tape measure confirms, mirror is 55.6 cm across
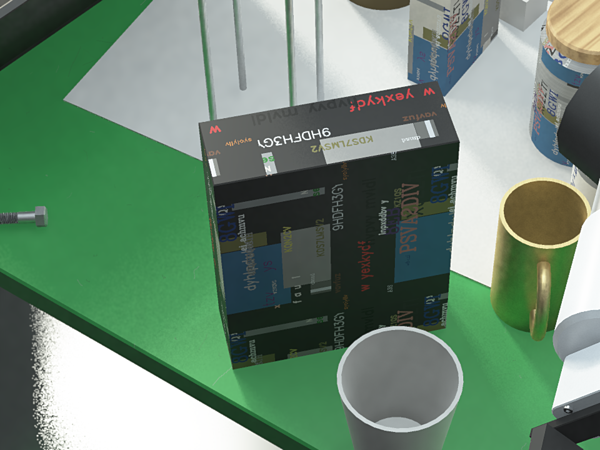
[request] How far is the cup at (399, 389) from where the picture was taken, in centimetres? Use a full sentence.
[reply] The range from the camera to the cup at (399, 389) is 118.7 cm.
